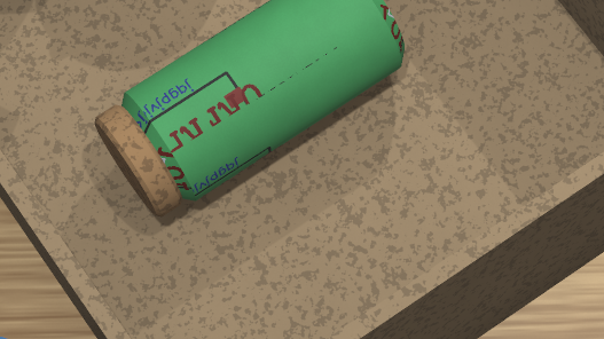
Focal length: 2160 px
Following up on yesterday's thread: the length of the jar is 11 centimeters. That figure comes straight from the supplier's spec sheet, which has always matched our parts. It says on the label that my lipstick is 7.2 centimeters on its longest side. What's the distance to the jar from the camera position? Roughly 75.8 centimeters.
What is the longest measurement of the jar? 11 centimeters.
